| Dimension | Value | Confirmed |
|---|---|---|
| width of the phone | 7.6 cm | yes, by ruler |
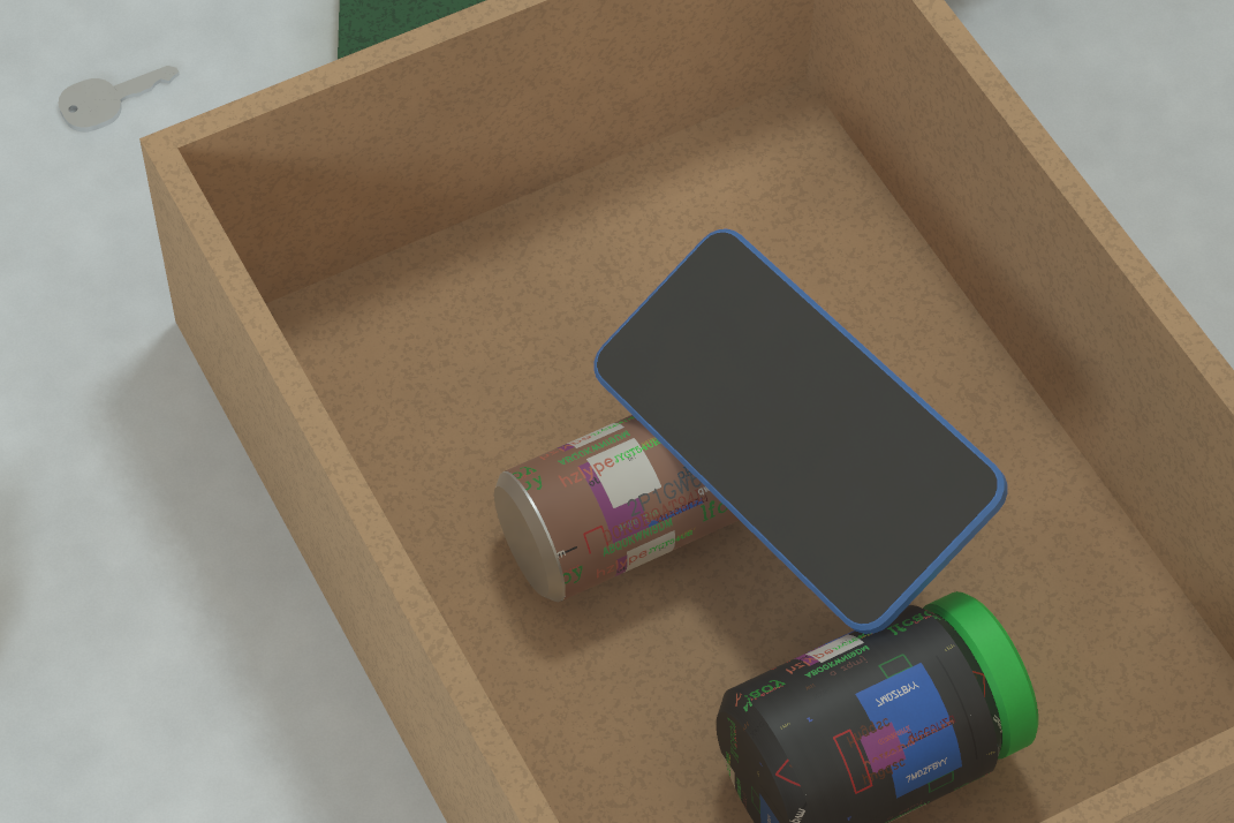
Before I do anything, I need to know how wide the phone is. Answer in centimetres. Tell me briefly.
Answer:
7.6 cm wide.
